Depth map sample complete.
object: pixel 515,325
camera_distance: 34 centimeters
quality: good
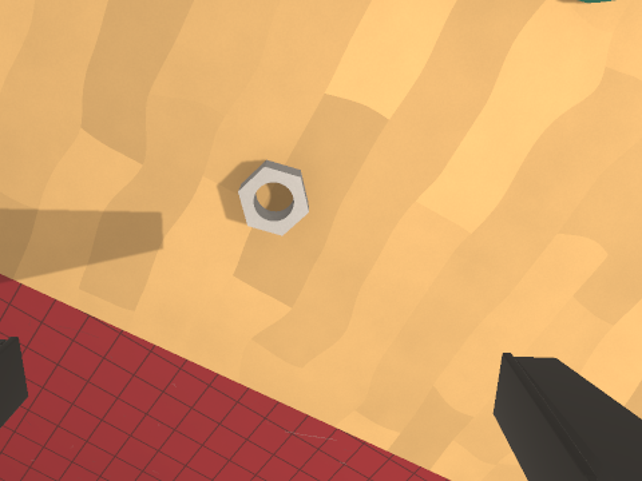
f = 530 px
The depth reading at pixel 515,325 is 34 centimeters.
